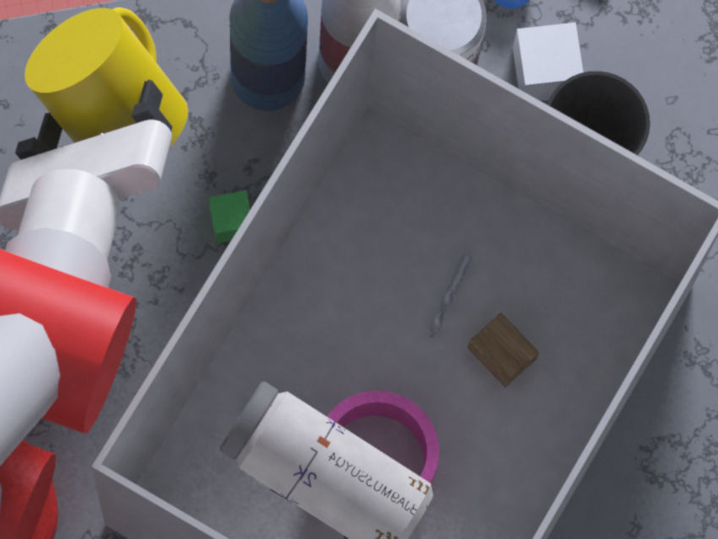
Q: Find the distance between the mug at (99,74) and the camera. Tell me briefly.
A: I'd say 2.46 meters.
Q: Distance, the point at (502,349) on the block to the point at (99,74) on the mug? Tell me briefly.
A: That's roughly 0.39 meters.
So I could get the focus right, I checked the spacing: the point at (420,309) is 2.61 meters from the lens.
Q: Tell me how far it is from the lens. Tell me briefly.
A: 2.61 meters, as you mentioned.
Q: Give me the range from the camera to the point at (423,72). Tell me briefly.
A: It's 2.5 meters away.
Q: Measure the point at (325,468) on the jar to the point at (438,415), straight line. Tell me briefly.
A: I get 0.21 meters.
